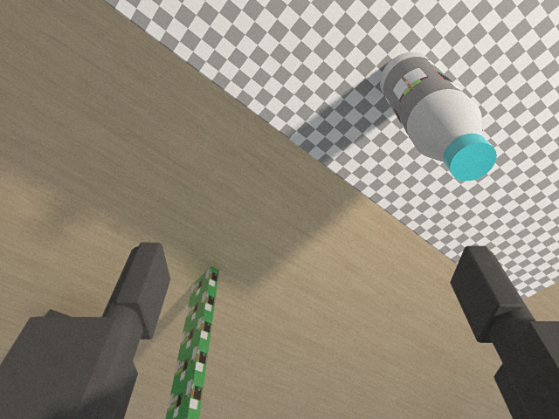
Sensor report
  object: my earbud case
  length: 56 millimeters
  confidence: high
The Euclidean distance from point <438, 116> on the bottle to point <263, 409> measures 2435 millimeters.
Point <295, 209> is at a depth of 1356 millimeters.
